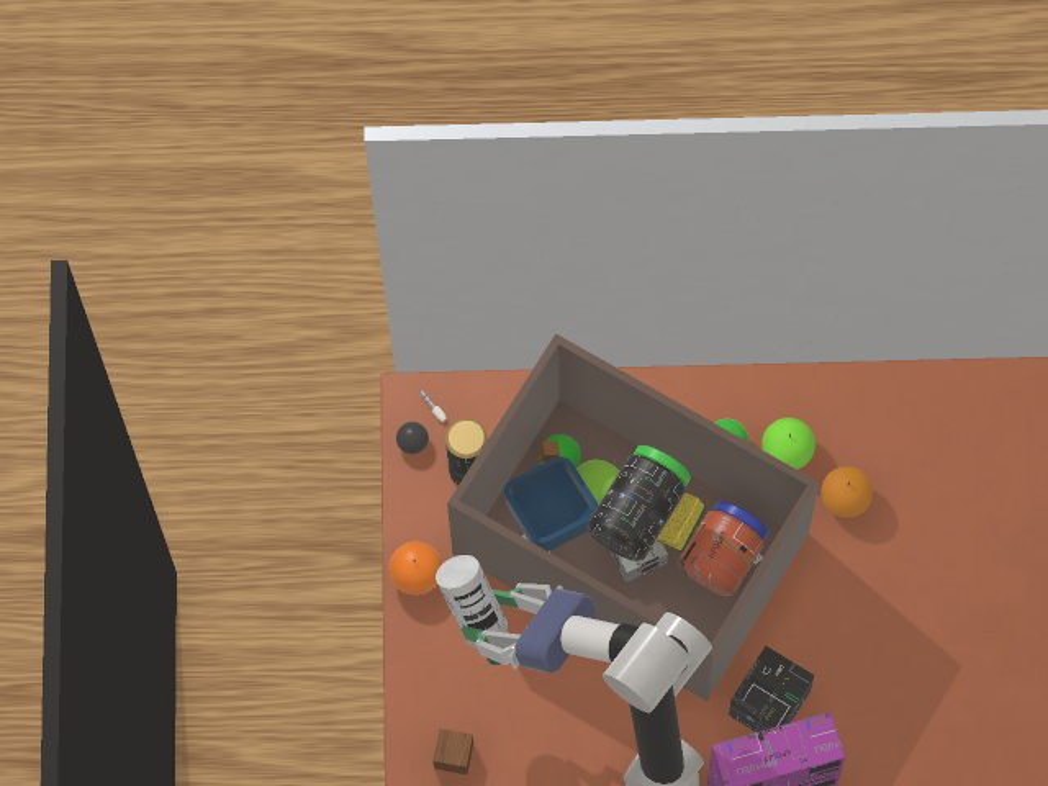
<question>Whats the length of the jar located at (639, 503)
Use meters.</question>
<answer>0.14 metres</answer>
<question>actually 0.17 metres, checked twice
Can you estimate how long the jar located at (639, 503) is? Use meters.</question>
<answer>0.17 metres</answer>
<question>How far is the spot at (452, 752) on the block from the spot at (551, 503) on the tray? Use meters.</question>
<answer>0.43 metres</answer>
